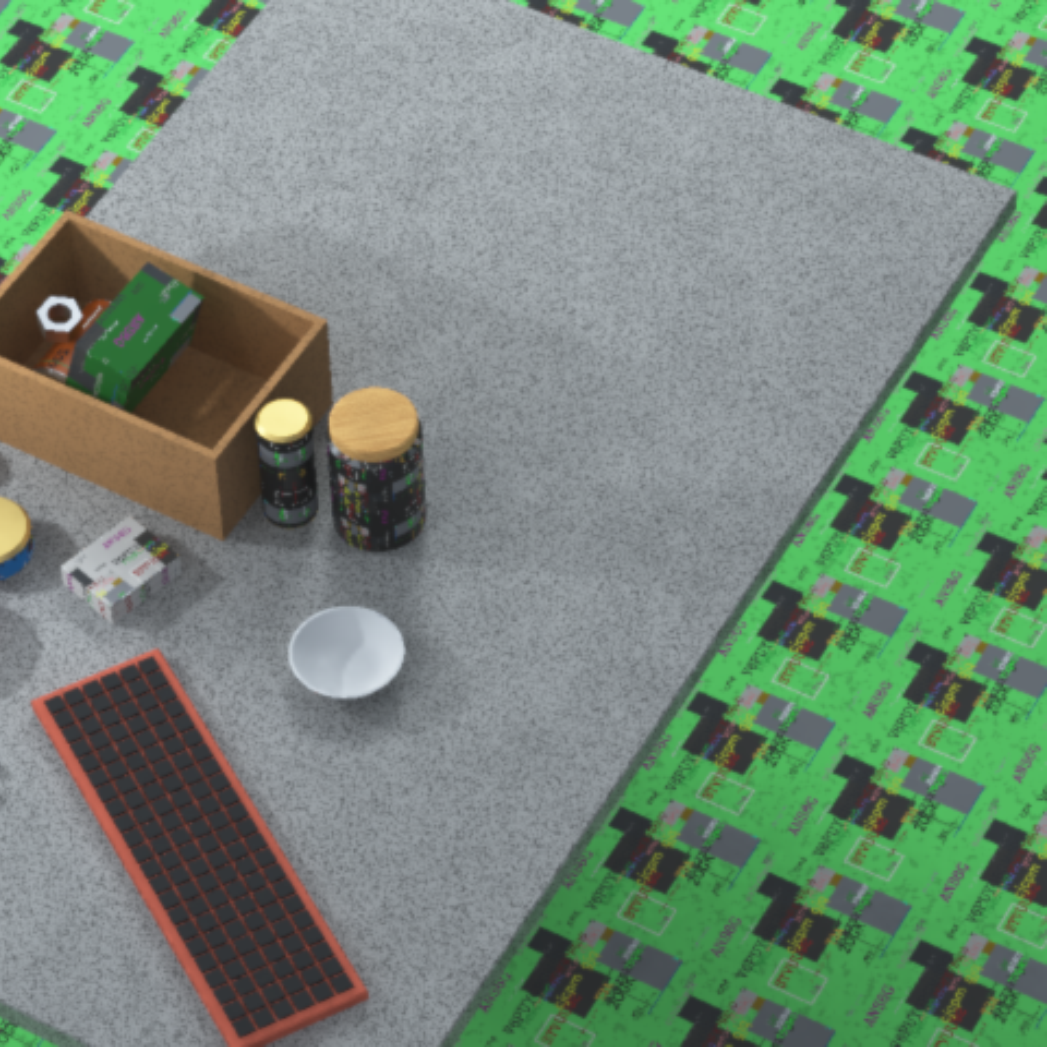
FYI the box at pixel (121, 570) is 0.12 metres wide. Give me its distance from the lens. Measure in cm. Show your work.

Actual span = 12.0 cm (from the question)
Endpoints: (83, 598), (158, 541)
Span in pixels = sqrt((158 - 83)^2 + (598 - 541)^2) = 94 px
Focal length: about 4400 px
Depth = focal length * actual span / span in pixels = 4400 * 12.0 / 94 = 561.7 cm
